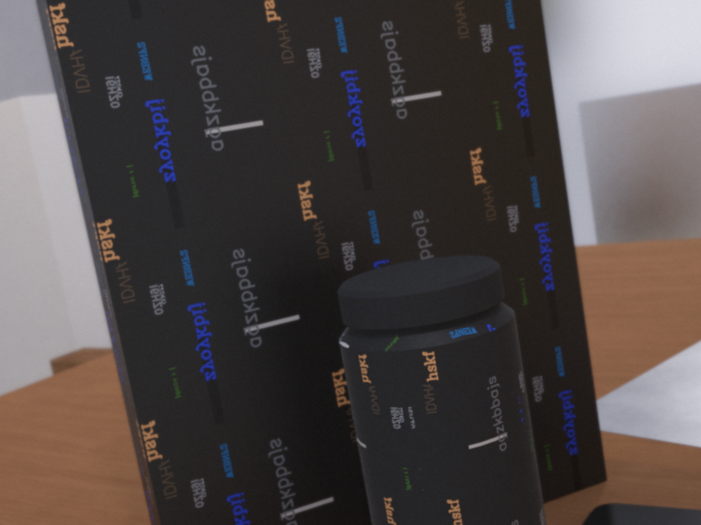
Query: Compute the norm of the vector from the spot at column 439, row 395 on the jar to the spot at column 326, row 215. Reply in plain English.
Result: The distance is about 118 mm.
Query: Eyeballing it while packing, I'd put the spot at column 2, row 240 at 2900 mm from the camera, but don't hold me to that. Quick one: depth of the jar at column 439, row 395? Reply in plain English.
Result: Roughly 302 mm.
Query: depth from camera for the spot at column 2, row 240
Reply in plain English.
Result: I'd say 2666 mm.
